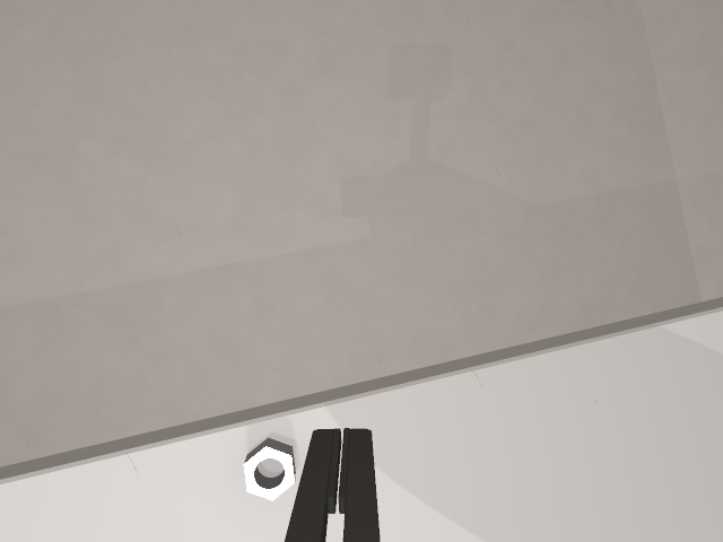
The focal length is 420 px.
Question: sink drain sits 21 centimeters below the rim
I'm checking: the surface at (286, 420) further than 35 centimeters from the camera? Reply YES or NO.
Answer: NO

